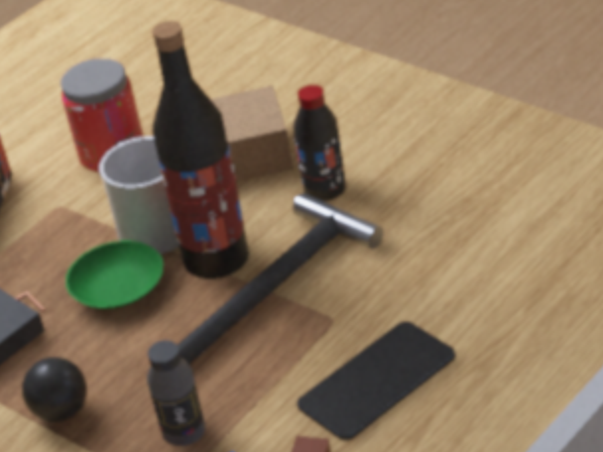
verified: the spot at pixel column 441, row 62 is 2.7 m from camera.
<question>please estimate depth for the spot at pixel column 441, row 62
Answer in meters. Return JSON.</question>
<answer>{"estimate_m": 2.7}</answer>
